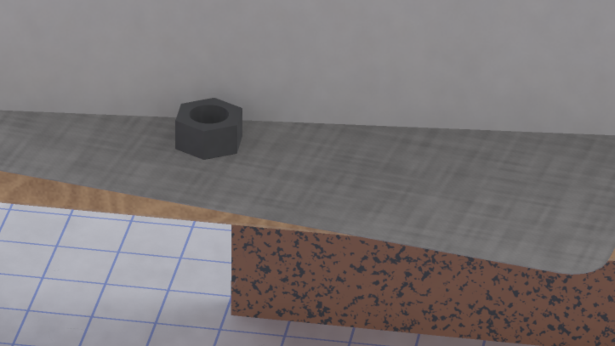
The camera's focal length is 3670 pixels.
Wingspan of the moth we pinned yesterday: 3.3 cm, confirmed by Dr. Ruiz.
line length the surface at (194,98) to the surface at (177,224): 155.7 cm
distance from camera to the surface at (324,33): 113.1 cm
